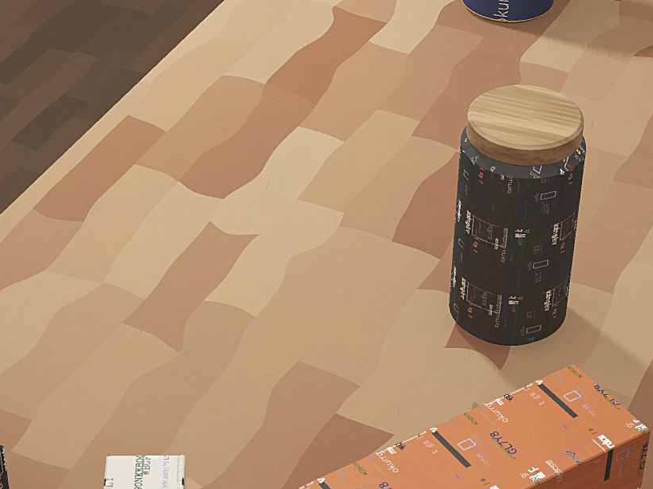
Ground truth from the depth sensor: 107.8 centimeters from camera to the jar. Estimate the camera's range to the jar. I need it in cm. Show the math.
Depth = 107.8 cm (your figure)
Answer: 107.8 cm
